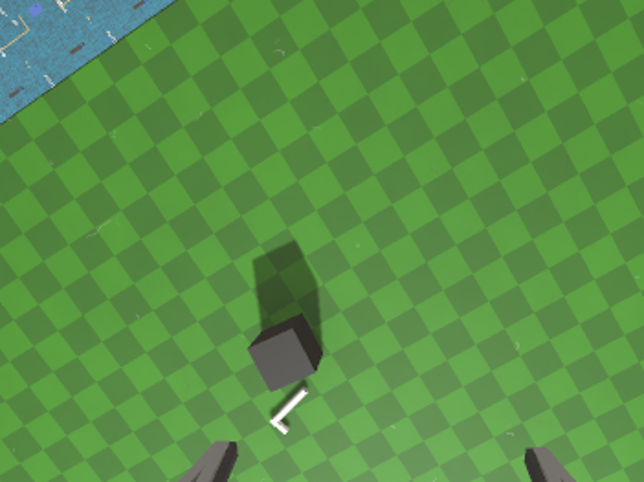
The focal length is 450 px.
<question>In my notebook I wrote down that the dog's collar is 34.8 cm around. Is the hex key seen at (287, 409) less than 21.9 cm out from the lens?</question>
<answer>no</answer>
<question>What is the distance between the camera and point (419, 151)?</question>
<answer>27.2 cm</answer>
